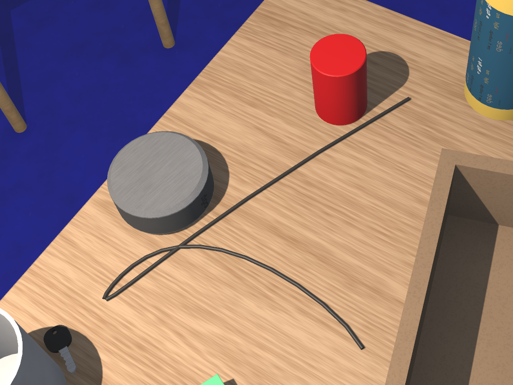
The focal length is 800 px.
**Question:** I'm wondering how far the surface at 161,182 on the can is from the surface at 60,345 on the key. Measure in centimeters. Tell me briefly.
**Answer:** Around 14.9 centimeters.

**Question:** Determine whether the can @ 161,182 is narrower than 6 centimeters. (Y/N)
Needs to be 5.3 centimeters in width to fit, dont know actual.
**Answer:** N

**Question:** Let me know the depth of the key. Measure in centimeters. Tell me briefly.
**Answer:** 62 centimeters or so.

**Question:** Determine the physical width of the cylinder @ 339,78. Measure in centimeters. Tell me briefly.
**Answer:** I'd put it at 4.5 centimeters.

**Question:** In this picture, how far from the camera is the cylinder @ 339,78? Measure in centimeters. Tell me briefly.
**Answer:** Roughly 64.7 centimeters.

